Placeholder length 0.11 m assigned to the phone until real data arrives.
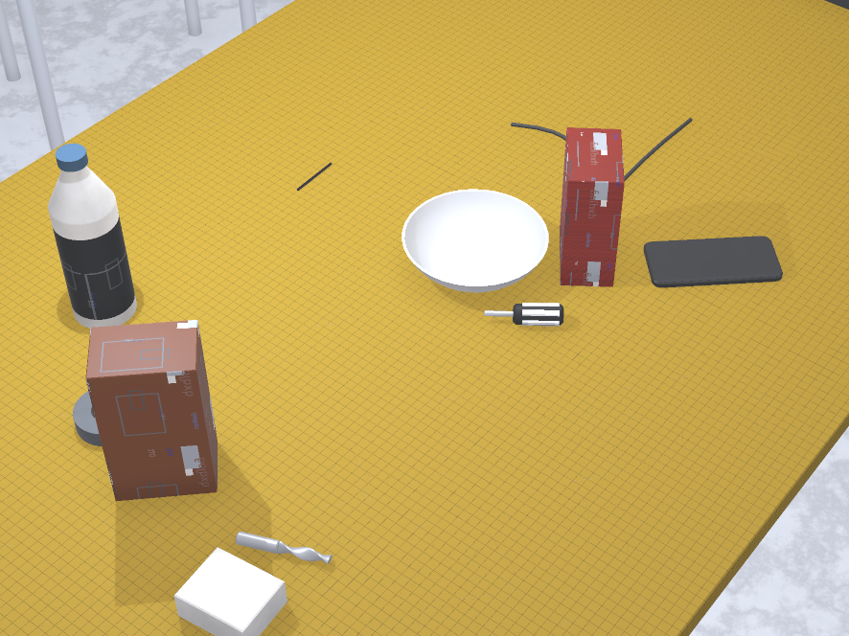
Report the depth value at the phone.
1.7 m.
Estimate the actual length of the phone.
0.15 m.
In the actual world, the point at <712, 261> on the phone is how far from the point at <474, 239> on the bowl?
0.28 m.
